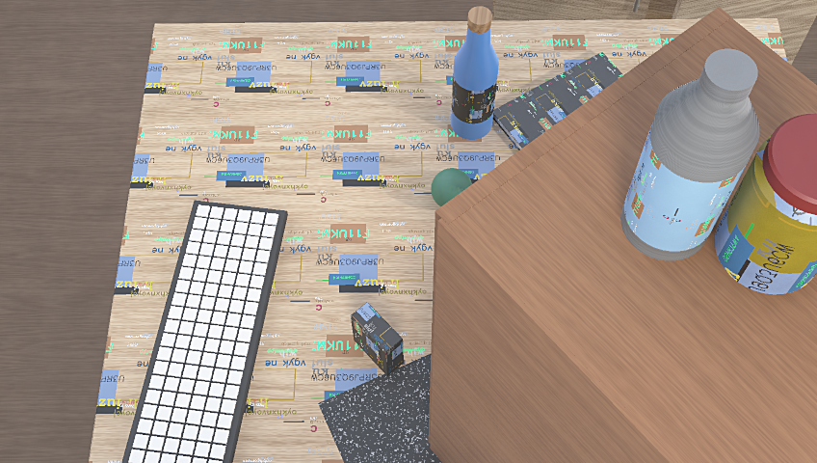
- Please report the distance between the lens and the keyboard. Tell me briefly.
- Looks like 128.5 centimetres.
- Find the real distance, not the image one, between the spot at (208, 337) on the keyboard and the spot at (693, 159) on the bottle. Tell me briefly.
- Approximately 81.8 centimetres.
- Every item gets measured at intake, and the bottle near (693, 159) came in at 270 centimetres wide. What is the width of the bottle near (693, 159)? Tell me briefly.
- That 270 centimetres doesn't fit this picture. I'd estimate 6.2 centimetres.
